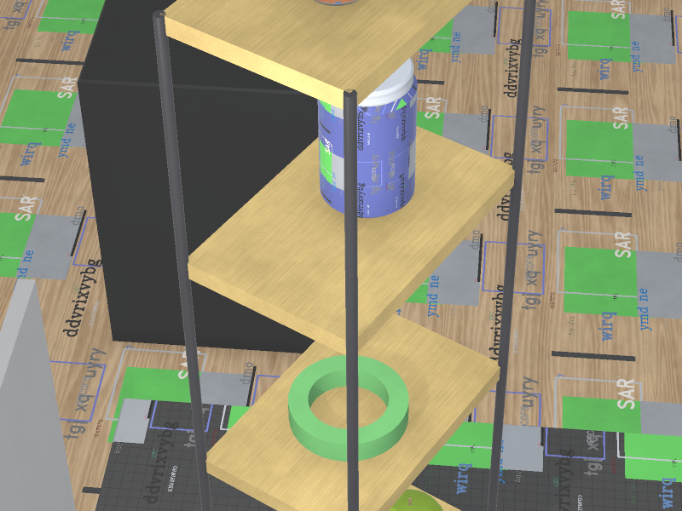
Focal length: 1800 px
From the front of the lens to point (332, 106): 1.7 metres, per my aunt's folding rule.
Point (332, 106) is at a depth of 1.7 metres.
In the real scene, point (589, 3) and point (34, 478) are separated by 2.83 metres, point to point.
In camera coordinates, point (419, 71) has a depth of 4.6 metres.
